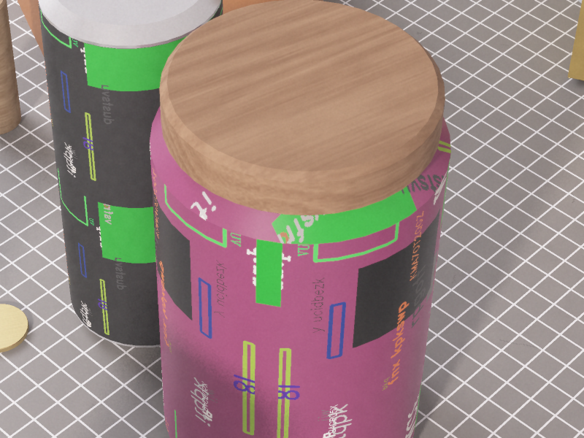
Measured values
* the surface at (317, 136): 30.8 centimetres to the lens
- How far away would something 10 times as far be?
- 308 centimetres
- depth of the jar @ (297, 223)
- 30.9 centimetres
